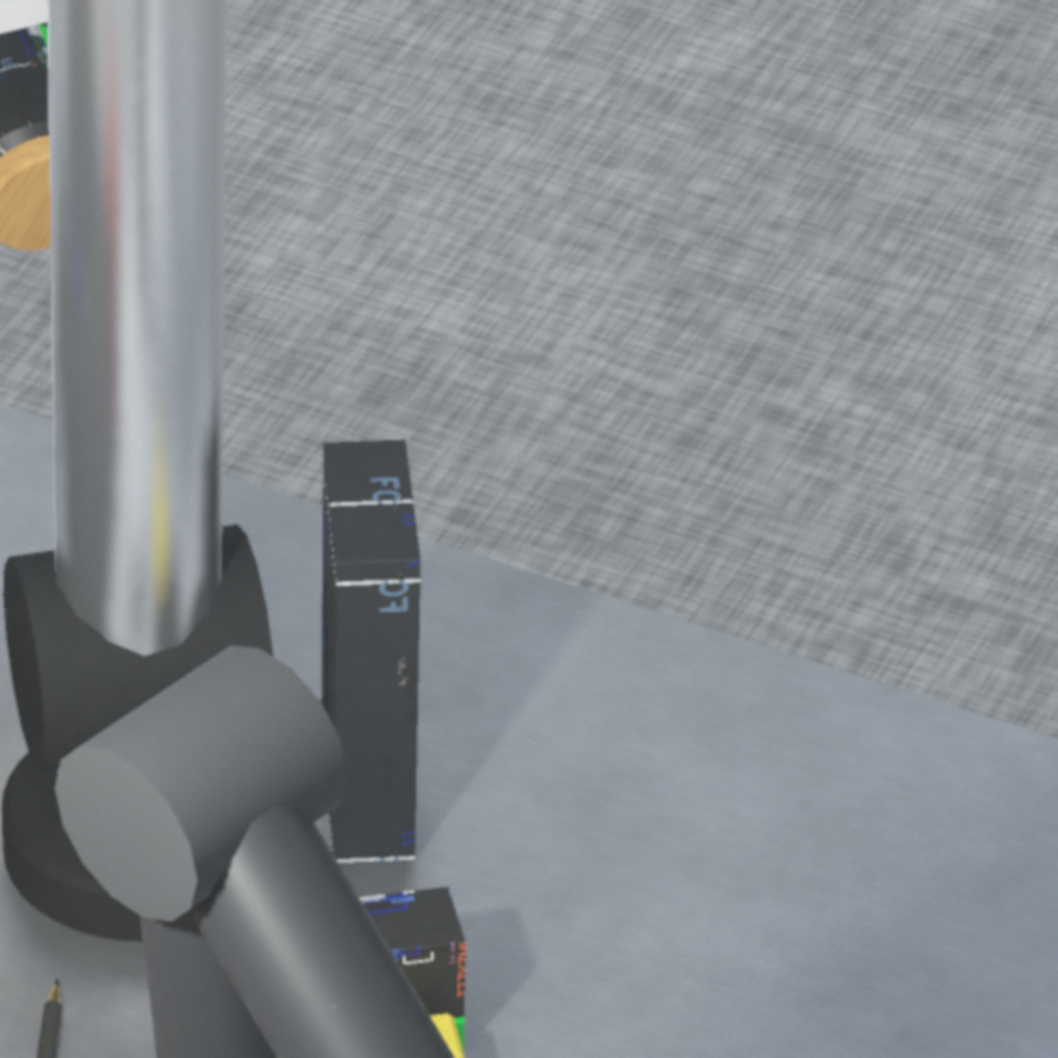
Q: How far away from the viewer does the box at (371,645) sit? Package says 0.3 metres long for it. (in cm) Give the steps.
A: Actual size ≈ 30.0 cm (from the question)
Endpoints: (369, 862), (372, 440)
Size in the image = √((372 − 369)² + (862 − 440)²) = 422 px
Focal length ≈ 7000 px
Depth = focal length × actual size / size in the image = 7000 × 30.0 / 422 = 497.6 cm
